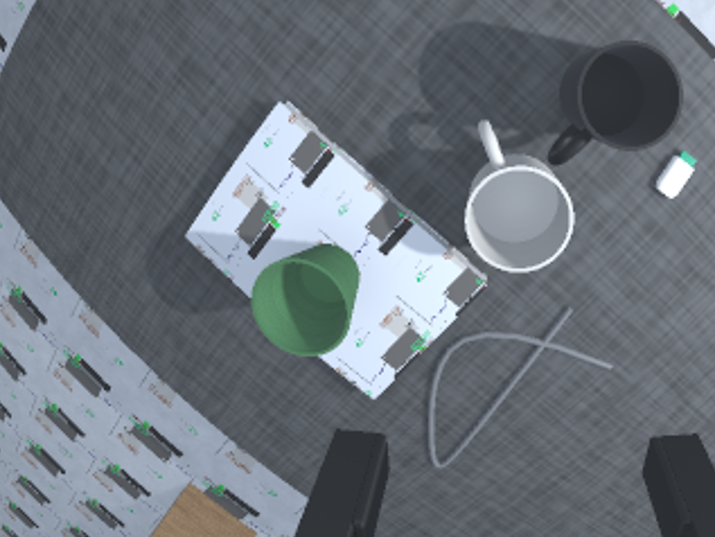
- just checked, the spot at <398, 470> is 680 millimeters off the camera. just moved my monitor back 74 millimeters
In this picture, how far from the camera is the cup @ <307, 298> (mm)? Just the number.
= 579
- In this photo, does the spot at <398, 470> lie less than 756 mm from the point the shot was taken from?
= Yes
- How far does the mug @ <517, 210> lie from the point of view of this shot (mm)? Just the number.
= 533
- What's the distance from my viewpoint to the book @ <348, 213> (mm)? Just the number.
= 554
